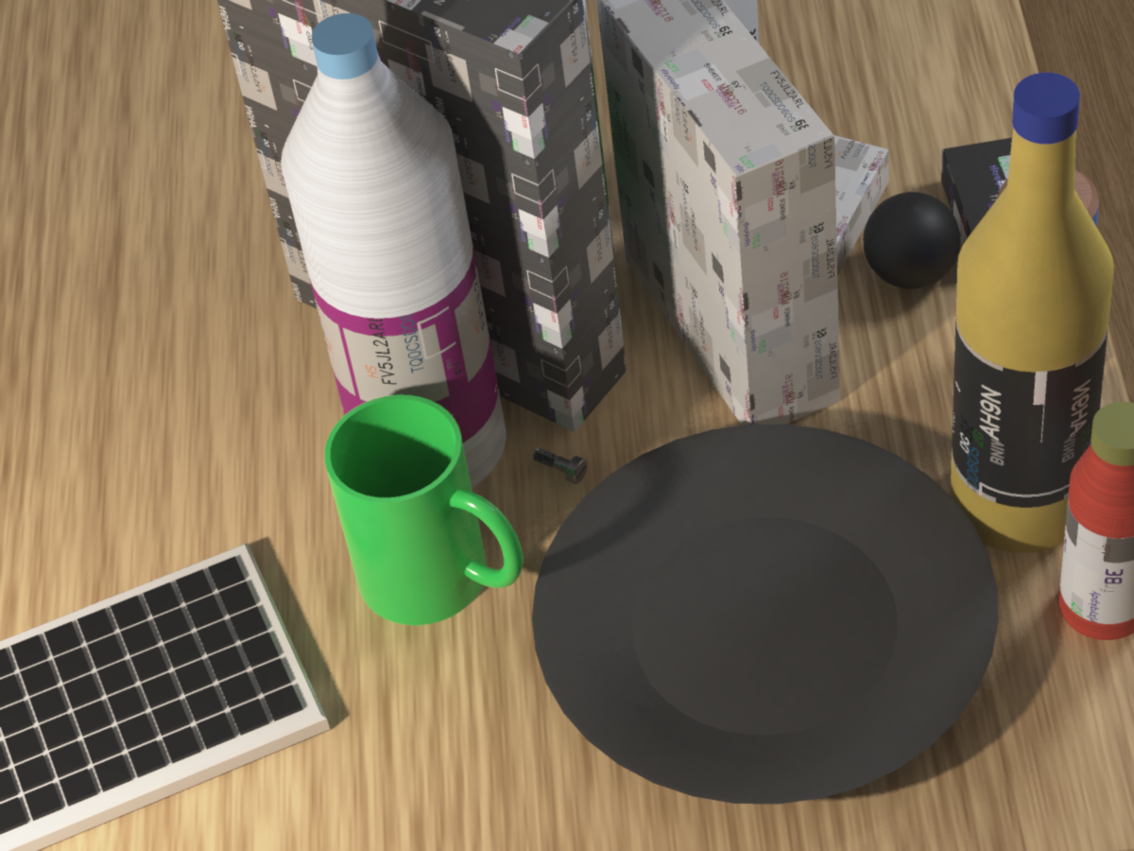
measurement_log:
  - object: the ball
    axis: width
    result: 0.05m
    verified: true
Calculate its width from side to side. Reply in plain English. No need to estimate: it's 0.05m.
